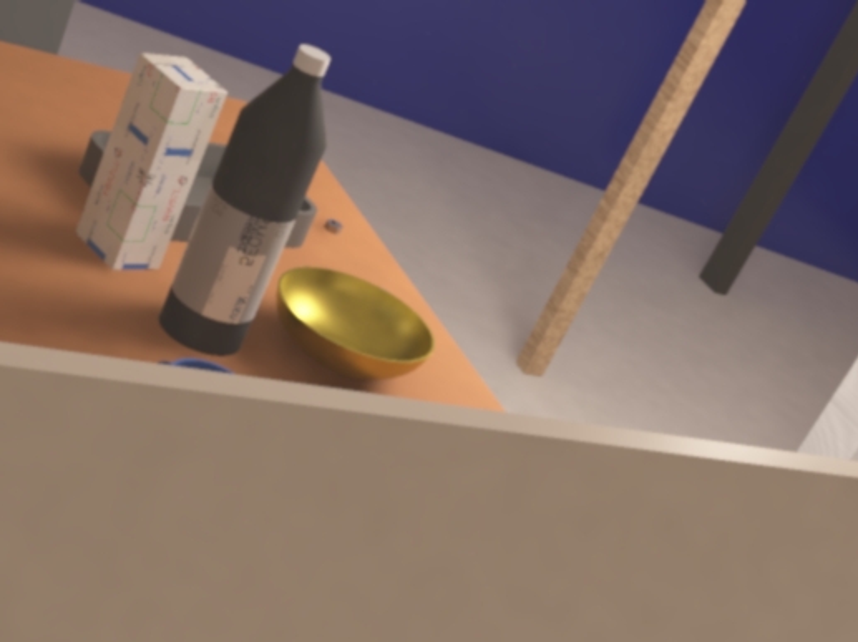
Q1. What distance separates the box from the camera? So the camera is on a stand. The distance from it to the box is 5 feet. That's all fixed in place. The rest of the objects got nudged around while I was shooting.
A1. It's 5 feet away.

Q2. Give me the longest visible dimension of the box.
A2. 0.7 feet.

